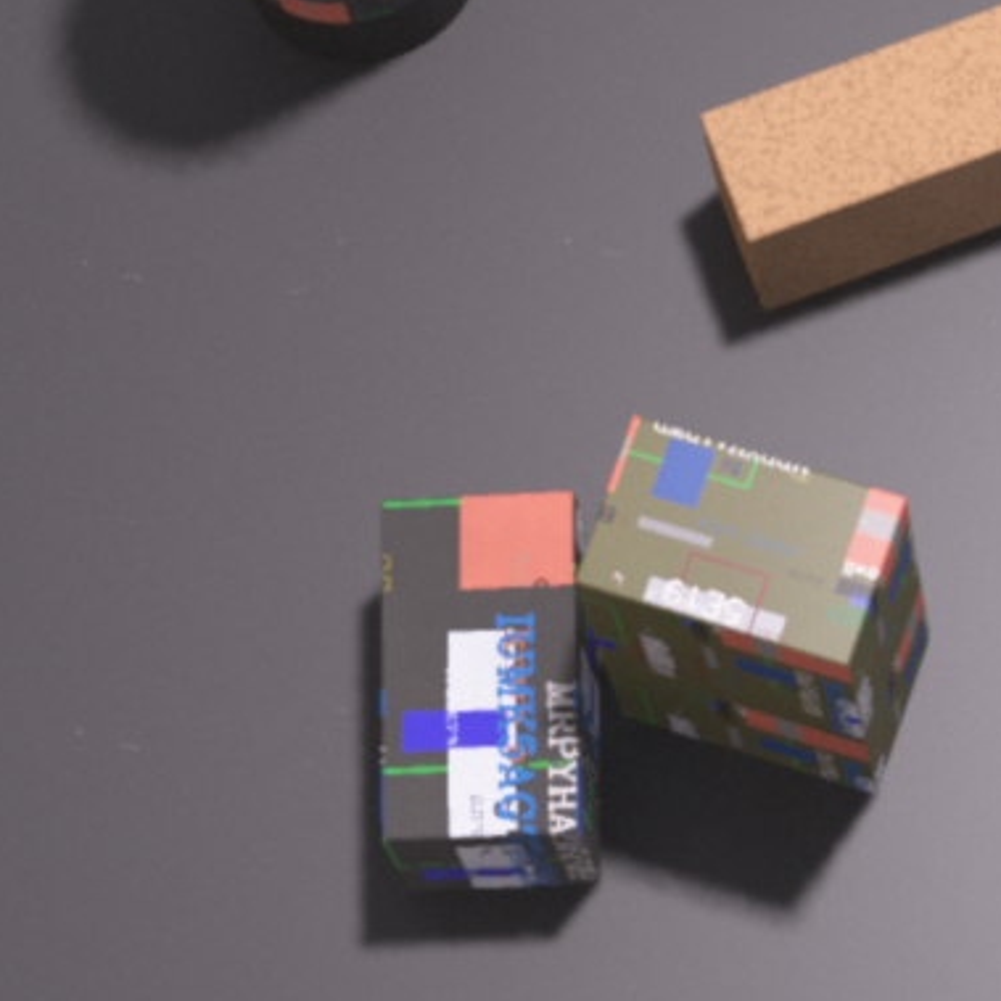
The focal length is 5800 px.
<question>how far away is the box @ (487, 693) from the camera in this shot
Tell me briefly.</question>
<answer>In camera coordinates, the box @ (487, 693) has a depth of 6.3 feet.</answer>
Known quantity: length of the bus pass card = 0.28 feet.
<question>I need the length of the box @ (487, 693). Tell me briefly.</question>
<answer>Along its longest axis, the box @ (487, 693) measures 0.4 feet.</answer>
